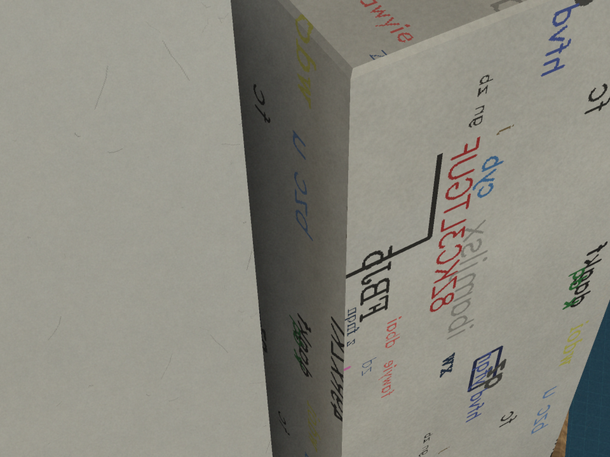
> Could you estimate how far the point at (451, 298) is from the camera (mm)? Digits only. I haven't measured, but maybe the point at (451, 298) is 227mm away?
167
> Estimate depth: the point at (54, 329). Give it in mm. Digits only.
138
